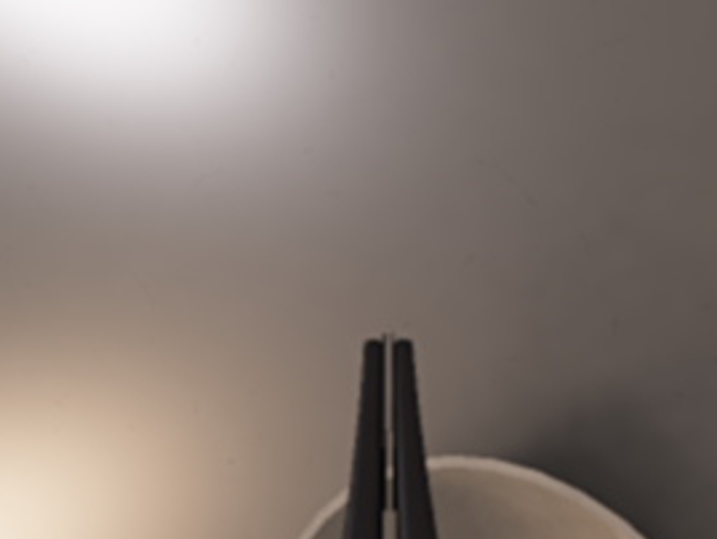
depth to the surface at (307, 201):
29.3 cm
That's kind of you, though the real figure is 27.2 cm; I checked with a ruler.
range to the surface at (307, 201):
27.2 cm
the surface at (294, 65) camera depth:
27.5 cm
